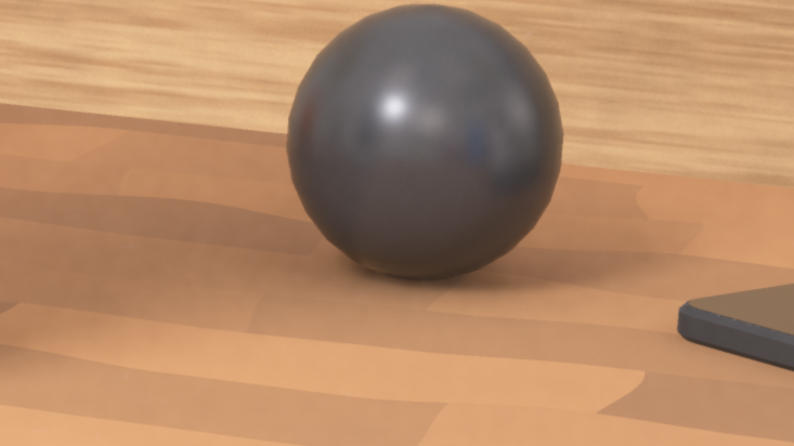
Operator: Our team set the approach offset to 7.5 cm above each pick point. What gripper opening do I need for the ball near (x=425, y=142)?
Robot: 6.6 cm
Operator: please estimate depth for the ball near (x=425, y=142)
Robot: 104.6 cm
